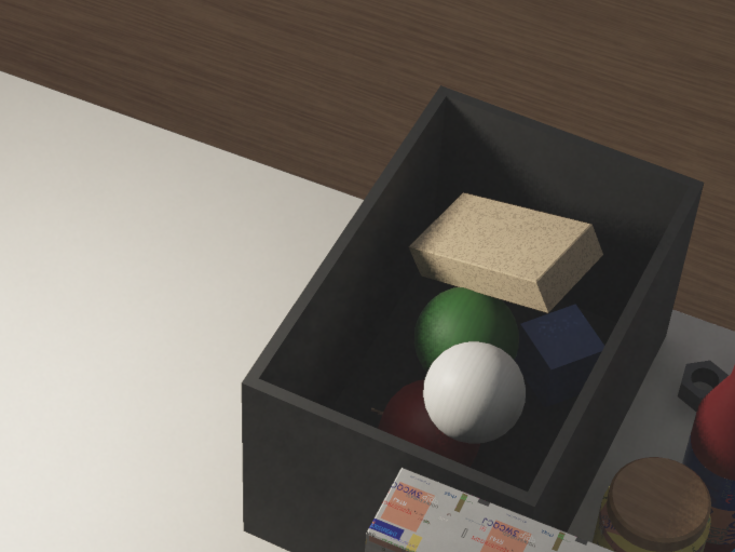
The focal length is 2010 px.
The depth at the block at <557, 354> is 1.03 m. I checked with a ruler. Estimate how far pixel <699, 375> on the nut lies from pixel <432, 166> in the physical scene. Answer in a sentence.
Going straight from pixel <699, 375> on the nut to pixel <432, 166> covers 0.18 m.

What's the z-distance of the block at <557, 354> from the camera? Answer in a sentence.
Measured from the camera, the block at <557, 354> is 1.03 m away.

